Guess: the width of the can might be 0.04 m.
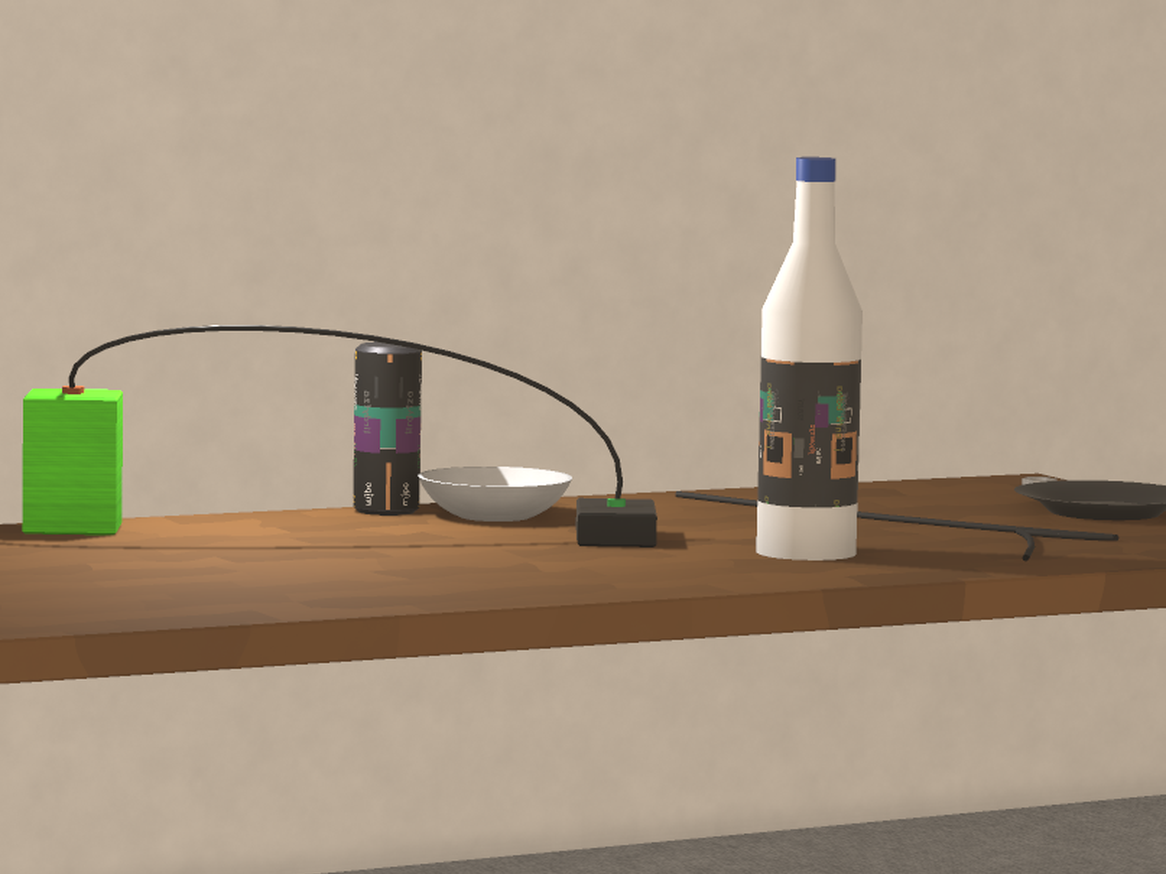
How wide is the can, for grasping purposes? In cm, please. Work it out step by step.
Distance from the camera ≈ 383.4 cm
Edge pixels: (354, 428), (419, 429)
Span in pixels = sqrt((419 - 354)^2 + (429 - 428)^2) = 65 px
Focal length ≈ 4840 px
True span = distance from the camera * span in pixels / focal length = 383.4 * 65 / 4840 = 5.1 cm
